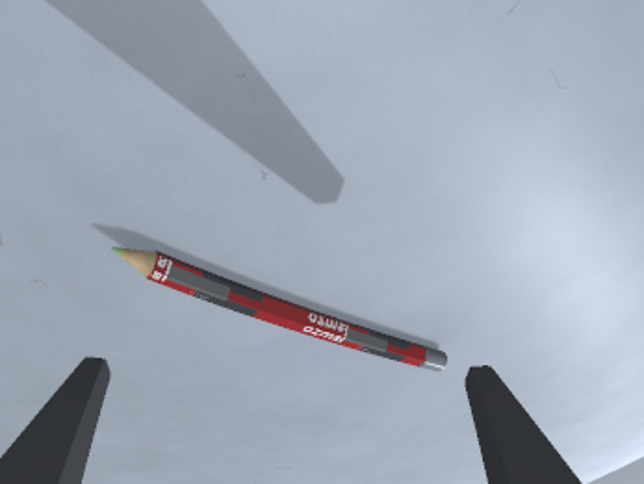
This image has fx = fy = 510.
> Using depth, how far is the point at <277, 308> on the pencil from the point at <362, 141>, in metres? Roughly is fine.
0.06
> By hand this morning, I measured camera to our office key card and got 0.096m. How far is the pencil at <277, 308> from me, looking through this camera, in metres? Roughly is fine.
0.15
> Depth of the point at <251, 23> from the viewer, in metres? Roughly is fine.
0.09
